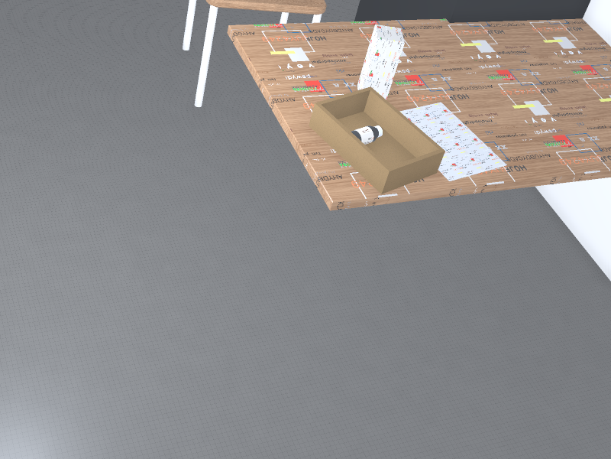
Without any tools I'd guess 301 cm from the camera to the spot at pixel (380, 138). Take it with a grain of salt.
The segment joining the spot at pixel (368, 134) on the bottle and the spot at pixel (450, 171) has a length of 24 cm.
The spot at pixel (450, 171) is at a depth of 254 cm.
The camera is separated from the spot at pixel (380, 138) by 258 cm.
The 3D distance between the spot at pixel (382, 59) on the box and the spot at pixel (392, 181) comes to 40 cm.
